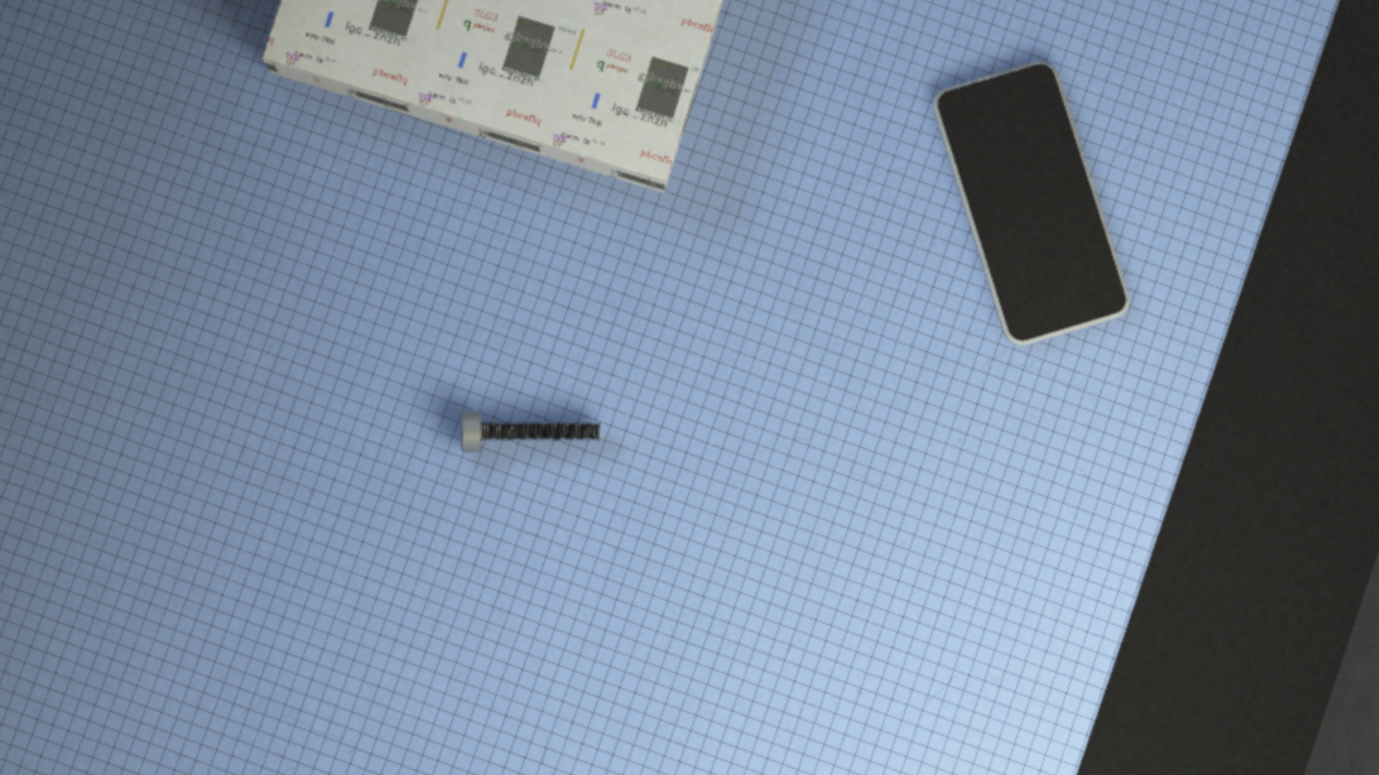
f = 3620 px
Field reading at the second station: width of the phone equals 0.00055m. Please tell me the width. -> It looks closer to 0.07m, so I'd double-check that 0.00055m.
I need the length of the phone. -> Approx. 0.15m
